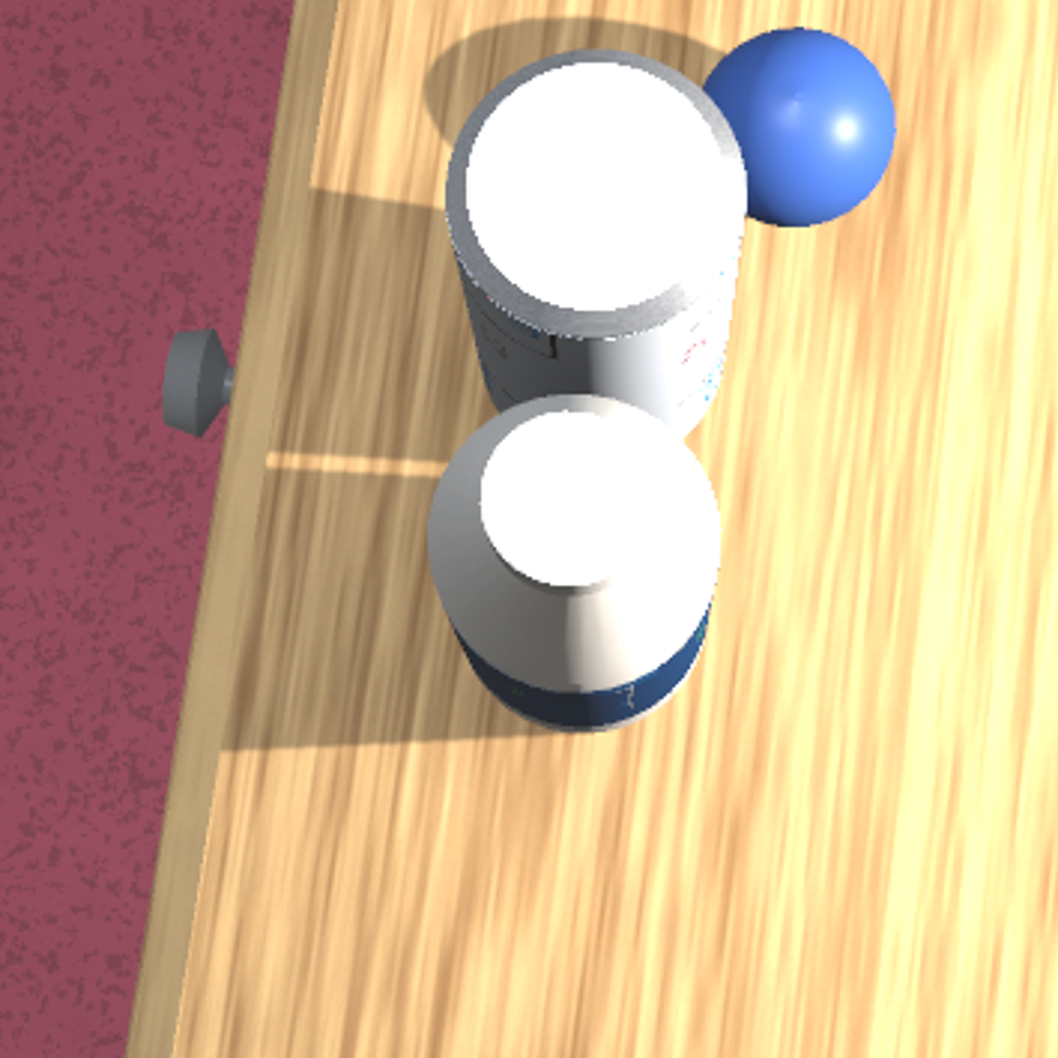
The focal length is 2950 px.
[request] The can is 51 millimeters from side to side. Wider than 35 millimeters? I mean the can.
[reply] Yep.
